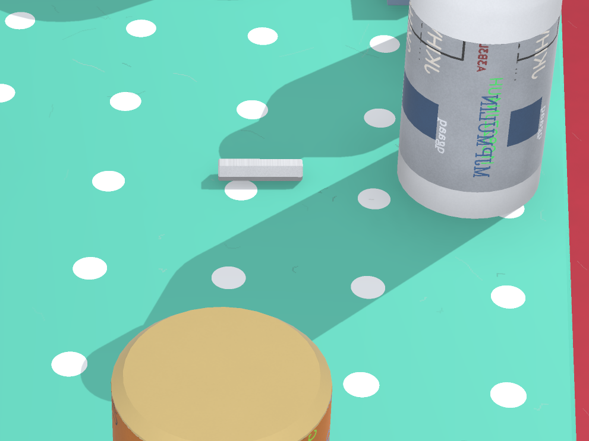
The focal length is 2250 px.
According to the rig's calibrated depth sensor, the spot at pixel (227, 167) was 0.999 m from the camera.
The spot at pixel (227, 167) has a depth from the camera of 0.999 m.
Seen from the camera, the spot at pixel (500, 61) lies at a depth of 0.935 m.
